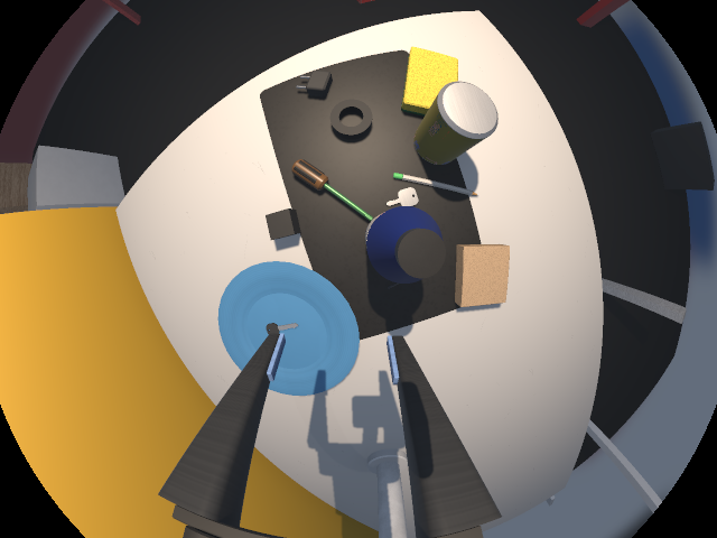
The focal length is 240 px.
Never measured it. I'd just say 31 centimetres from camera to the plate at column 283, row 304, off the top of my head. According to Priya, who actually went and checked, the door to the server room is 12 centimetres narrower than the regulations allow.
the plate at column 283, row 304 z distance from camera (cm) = 33
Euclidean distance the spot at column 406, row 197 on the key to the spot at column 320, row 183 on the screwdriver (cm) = 11
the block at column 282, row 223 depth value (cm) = 28
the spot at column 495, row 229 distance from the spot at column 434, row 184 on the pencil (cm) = 12
